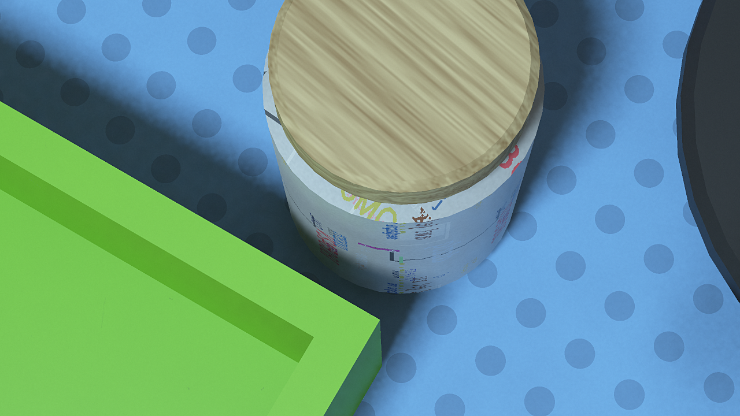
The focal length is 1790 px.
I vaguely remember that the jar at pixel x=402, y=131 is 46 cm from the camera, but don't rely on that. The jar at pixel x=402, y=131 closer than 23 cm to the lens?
no
